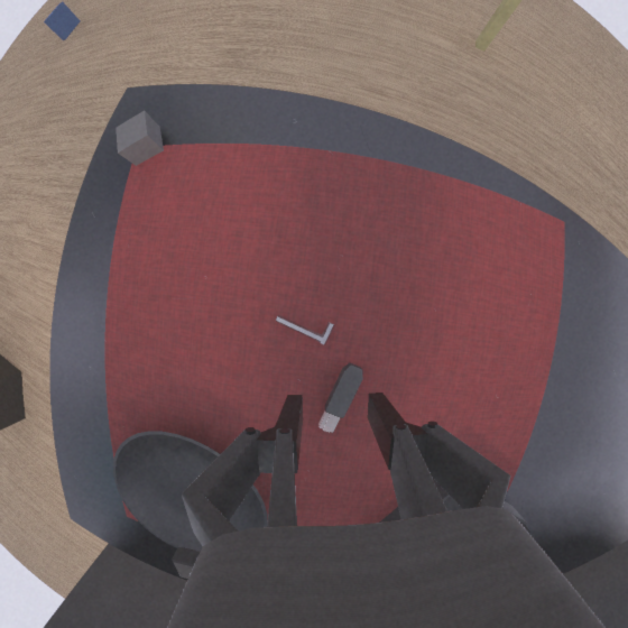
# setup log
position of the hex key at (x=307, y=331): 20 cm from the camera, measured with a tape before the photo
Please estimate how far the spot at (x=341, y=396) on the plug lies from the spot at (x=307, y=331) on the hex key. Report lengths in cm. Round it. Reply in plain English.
I get 5 cm.
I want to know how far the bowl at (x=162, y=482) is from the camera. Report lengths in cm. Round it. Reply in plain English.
21 cm.
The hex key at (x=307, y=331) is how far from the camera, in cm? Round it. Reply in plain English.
From what you told me, 20 cm.
